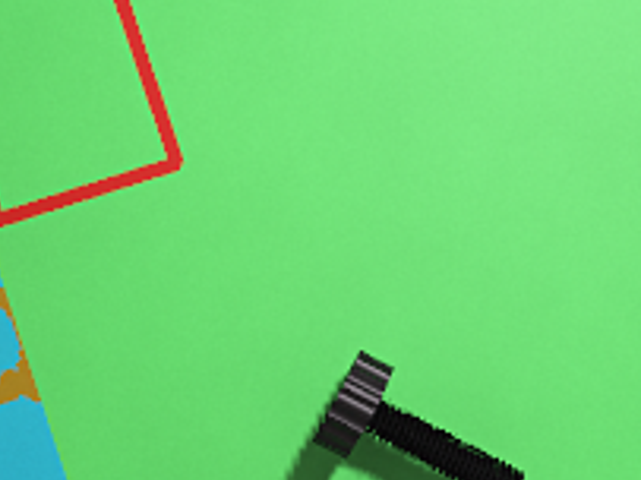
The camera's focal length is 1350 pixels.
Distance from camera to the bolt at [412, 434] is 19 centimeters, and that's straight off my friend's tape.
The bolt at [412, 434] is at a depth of 19 centimeters.
